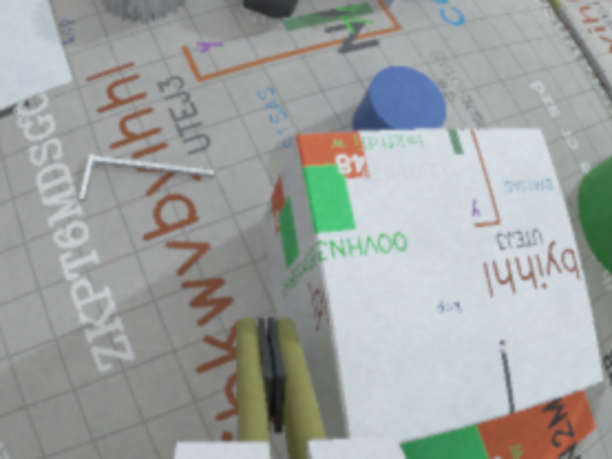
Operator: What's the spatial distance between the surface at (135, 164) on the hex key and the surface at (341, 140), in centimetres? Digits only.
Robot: 10.1
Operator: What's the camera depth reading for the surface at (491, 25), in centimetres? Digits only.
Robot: 27.8
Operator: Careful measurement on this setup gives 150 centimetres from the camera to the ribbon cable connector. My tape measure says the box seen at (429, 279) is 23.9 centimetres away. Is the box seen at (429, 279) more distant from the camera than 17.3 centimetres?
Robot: yes
